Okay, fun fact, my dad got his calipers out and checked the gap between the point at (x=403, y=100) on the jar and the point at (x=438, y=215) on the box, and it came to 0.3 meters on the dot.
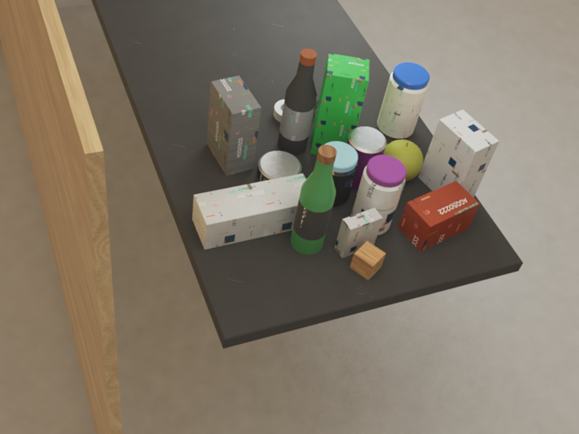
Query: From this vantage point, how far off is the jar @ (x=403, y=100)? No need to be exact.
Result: 1.7 meters
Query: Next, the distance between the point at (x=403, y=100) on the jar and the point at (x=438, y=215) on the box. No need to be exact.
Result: 0.3 meters
